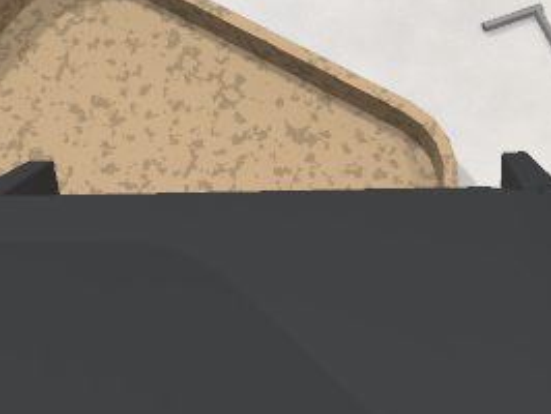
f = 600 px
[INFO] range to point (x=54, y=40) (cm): 18.5
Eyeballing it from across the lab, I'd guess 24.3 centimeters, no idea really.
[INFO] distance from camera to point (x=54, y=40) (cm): 18.5
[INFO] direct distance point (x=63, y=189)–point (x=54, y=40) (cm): 4.6
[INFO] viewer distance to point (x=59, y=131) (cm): 17.8
